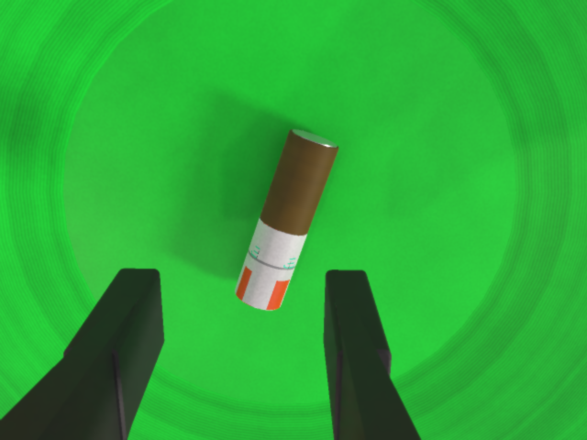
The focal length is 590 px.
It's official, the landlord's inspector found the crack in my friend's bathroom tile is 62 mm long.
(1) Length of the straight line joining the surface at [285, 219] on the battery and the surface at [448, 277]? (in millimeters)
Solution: 57 mm
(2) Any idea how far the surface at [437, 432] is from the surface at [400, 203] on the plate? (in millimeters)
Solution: 77 mm
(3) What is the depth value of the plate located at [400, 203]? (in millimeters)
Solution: 172 mm
